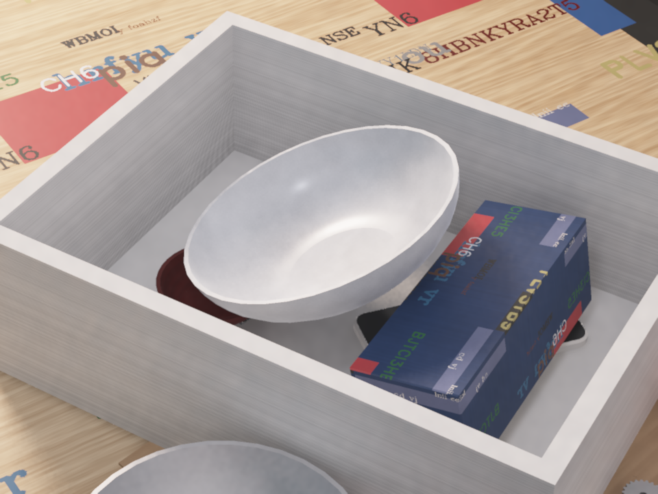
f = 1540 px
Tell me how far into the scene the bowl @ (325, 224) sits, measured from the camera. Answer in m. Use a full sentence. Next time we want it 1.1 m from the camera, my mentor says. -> The bowl @ (325, 224) has a depth from the camera of 1.09 m.
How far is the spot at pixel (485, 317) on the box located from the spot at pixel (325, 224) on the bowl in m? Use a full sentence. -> The 3D distance between the spot at pixel (485, 317) on the box and the spot at pixel (325, 224) on the bowl comes to 0.171 m.
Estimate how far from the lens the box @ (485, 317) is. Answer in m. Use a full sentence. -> The z-distance from the camera to the box @ (485, 317) is 0.965 m.
